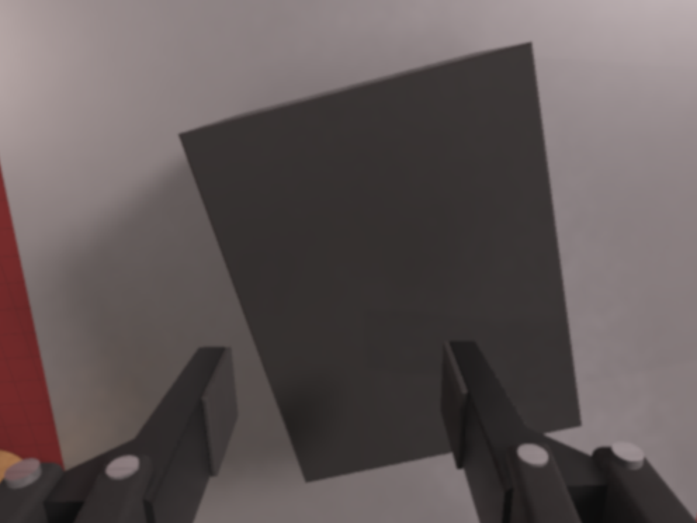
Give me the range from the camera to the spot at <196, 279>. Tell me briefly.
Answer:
The spot at <196, 279> is at a depth of 223 mm.
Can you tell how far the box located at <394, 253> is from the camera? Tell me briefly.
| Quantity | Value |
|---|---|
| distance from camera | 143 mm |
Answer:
The range from the camera to the box located at <394, 253> is 143 mm.
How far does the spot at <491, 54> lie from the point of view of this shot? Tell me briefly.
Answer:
Along the camera's viewing axis, the spot at <491, 54> is 124 mm out.
